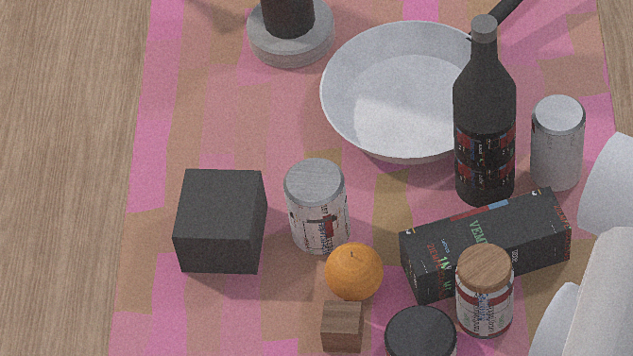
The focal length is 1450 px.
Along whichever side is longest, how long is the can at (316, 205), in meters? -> 0.13
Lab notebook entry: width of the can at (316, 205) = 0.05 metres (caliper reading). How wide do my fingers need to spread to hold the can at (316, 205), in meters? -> 0.05
